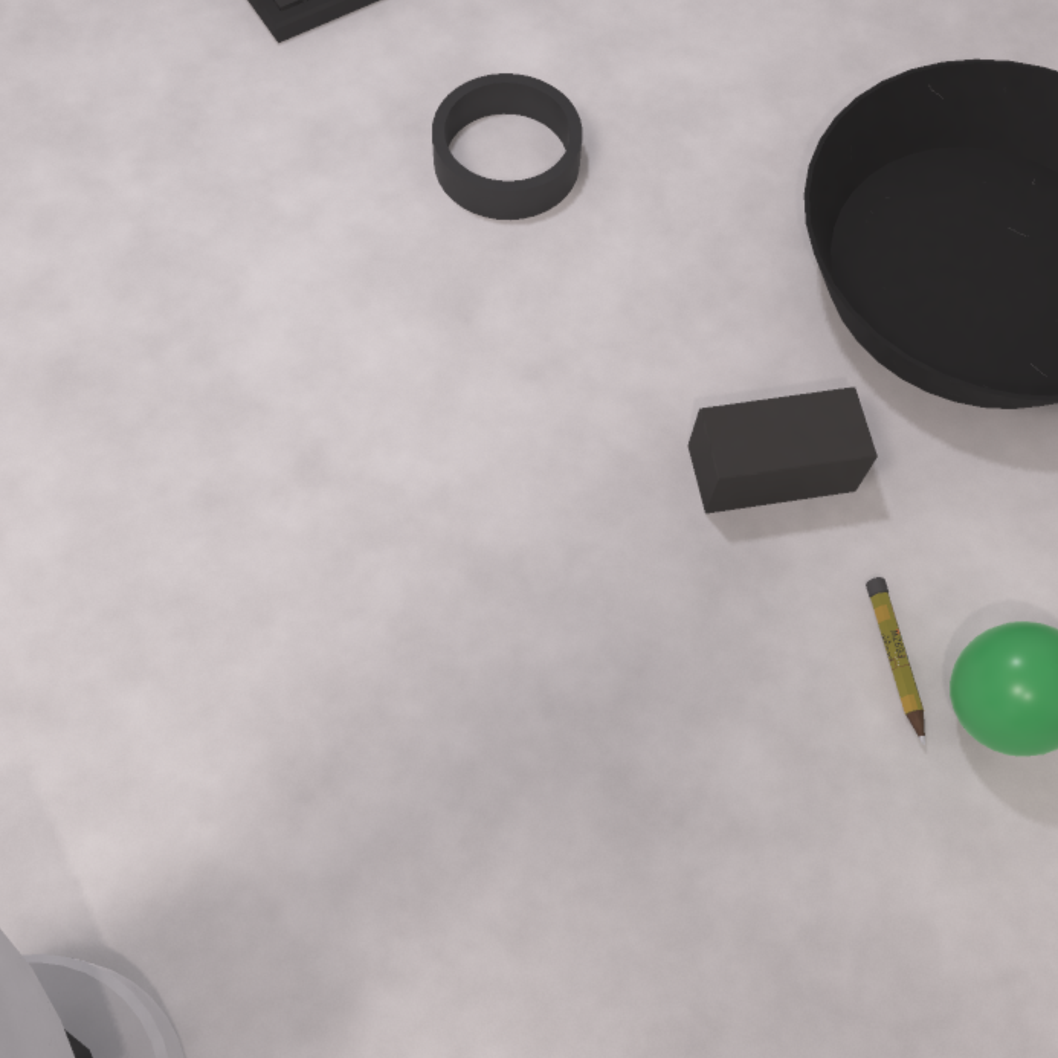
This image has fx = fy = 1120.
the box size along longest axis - 94 millimeters
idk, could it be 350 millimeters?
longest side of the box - 94 millimeters
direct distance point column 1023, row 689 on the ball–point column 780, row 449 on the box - 172 millimeters
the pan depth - 683 millimeters
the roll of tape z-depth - 700 millimeters
